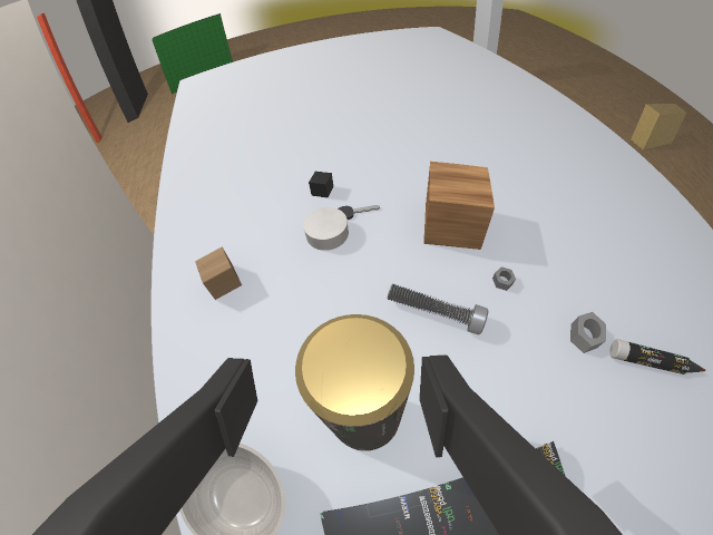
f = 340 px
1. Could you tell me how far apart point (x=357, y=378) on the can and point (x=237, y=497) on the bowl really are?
177 mm
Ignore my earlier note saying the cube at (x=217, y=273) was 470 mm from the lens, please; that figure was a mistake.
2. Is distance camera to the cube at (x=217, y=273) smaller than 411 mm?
yes
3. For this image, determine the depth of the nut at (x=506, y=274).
313 mm
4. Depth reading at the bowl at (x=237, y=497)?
210 mm
